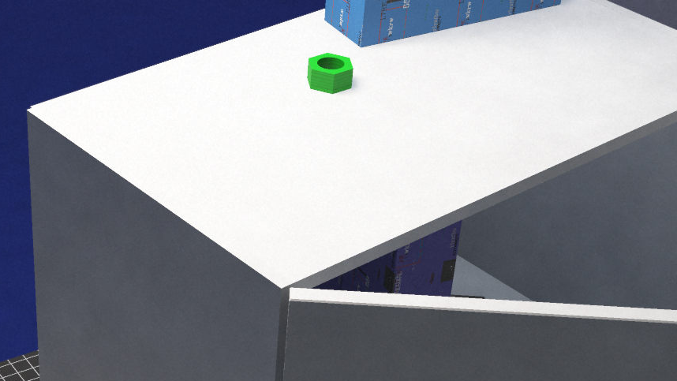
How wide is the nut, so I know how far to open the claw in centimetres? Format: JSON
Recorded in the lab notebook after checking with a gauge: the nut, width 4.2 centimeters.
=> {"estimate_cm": 4.2}
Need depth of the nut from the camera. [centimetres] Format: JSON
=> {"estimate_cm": 142}
